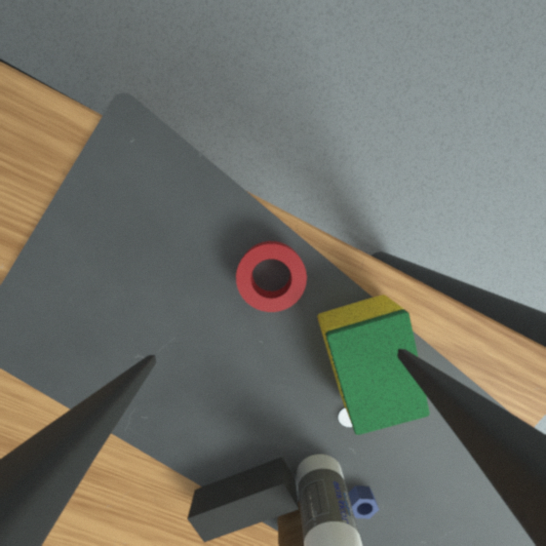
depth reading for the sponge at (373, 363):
0.2 m.
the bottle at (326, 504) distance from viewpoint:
0.22 m.
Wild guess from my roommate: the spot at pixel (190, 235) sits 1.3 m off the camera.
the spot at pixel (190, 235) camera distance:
0.21 m.
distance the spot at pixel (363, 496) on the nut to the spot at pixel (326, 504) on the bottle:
0.07 m.
